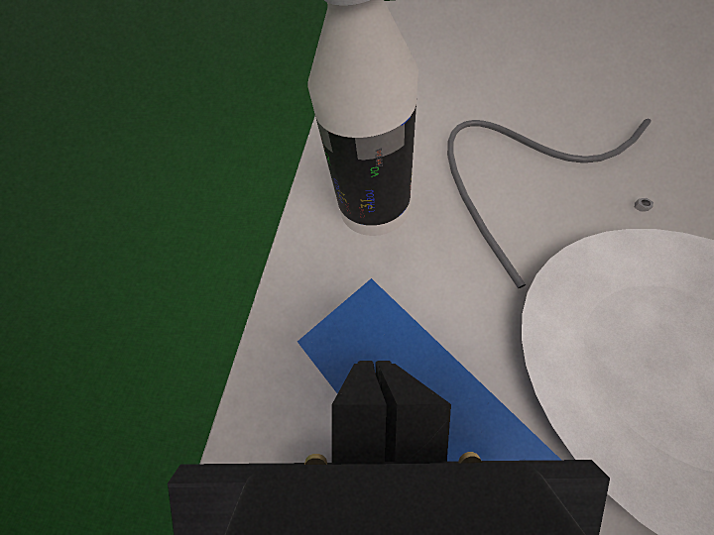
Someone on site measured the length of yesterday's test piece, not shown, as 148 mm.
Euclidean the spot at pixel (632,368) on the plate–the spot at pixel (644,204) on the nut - 142 mm
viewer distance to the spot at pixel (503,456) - 109 mm
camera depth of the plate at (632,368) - 180 mm
